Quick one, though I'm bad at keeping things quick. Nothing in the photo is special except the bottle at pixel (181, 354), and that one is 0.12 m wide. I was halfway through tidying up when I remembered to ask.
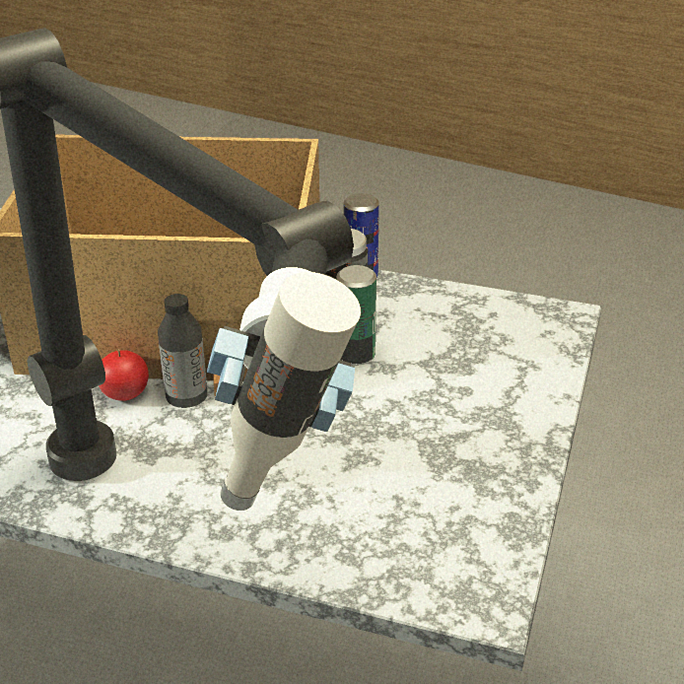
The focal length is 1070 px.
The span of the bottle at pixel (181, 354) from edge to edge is 0.12 m.
